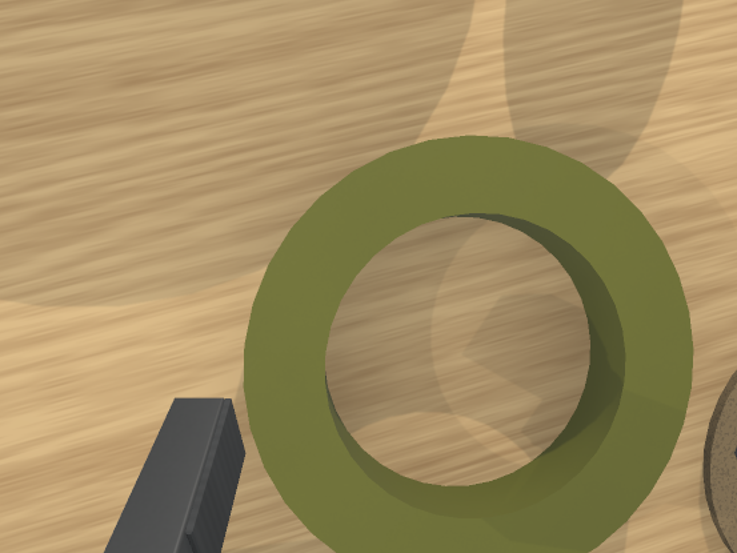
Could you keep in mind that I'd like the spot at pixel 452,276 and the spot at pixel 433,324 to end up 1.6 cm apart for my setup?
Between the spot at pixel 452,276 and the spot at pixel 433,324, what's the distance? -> 1.4 cm
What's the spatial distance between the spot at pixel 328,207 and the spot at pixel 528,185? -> 4.9 cm
